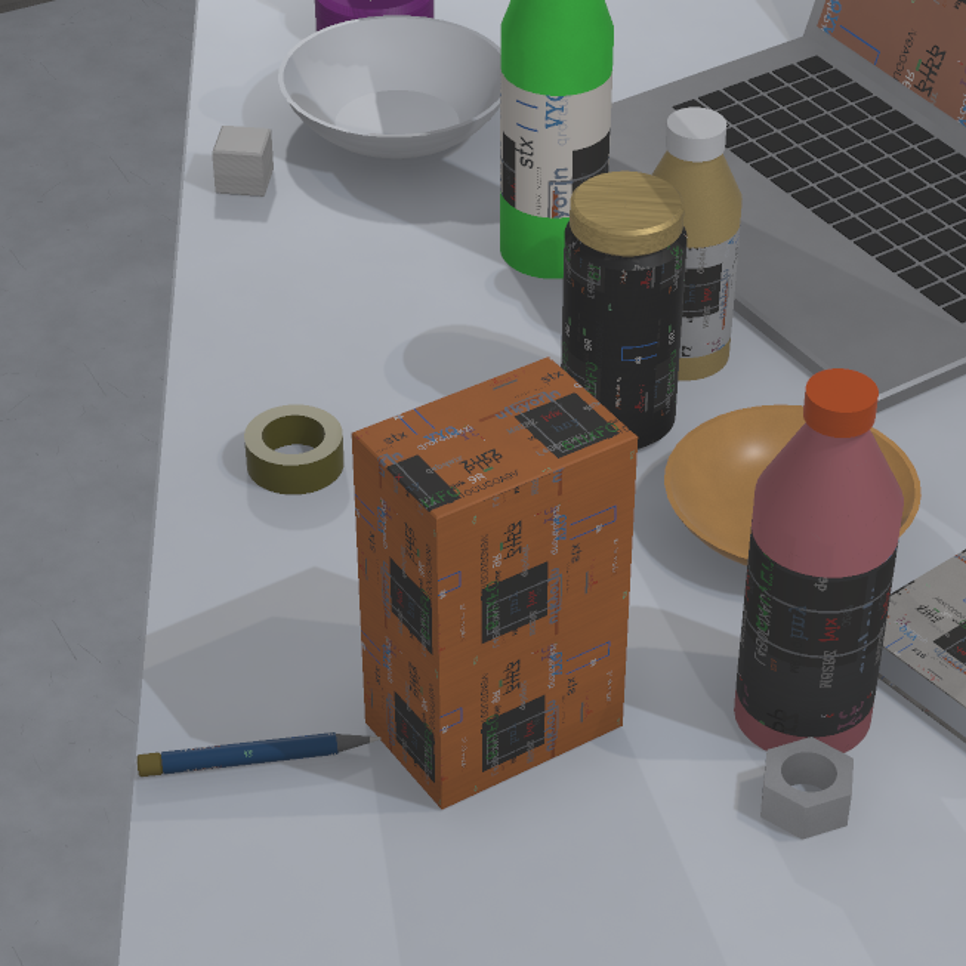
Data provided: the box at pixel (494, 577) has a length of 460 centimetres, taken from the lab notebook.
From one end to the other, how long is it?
Roughly 18.1 centimetres. The 460 centimetres figure must have the wrong number or unit.

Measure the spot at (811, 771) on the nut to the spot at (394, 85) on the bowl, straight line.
62.3 centimetres

